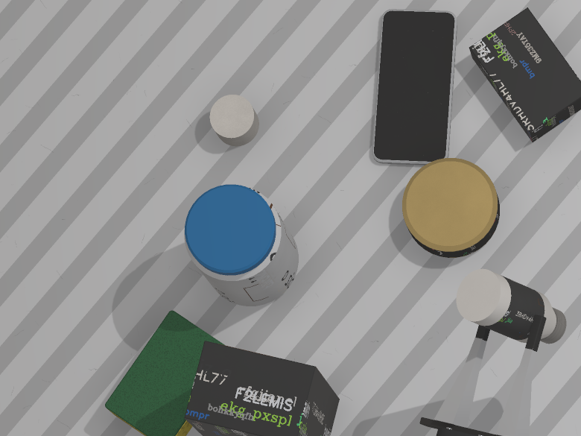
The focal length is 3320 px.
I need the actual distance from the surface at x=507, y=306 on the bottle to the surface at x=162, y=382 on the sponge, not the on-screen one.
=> Roughly 0.37 m in a straight line.
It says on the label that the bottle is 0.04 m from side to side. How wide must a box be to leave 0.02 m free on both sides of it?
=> That comes to 0.08 m.
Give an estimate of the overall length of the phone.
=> 0.13 m.
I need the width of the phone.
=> 0.06 m
